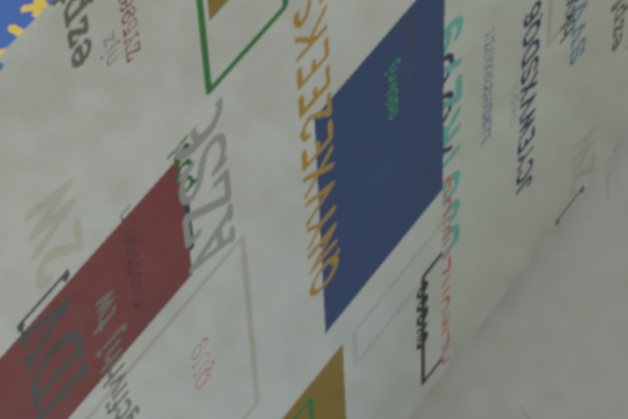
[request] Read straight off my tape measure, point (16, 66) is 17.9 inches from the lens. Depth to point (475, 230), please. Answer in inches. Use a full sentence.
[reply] The range from the camera to point (475, 230) is 27.8 inches.
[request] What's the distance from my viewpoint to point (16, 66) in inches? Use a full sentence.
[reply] The camera sees point (16, 66) at a depth of 17.9 inches.
